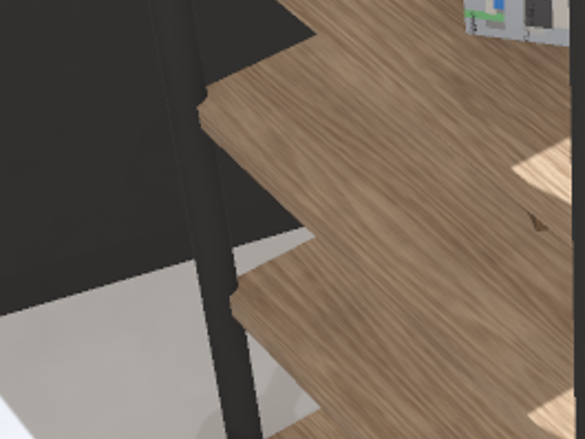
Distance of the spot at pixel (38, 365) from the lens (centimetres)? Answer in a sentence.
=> In camera coordinates, the spot at pixel (38, 365) has a depth of 133.3 centimeters.
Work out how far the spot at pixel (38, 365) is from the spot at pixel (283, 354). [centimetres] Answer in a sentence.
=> The segment joining the spot at pixel (38, 365) and the spot at pixel (283, 354) has a length of 27.4 centimeters.
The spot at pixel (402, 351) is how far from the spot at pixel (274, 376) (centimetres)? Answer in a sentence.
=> A straight line from the spot at pixel (274, 376) to the spot at pixel (402, 351) would be 21.8 centimeters long.
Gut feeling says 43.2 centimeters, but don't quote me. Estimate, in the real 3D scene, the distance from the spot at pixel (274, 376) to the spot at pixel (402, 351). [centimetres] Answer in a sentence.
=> The vector from the spot at pixel (274, 376) to the spot at pixel (402, 351) has a length of 21.8 centimeters.
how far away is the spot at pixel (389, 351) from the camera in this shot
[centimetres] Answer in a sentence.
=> The z-distance from the camera to the spot at pixel (389, 351) is 110.1 centimeters.
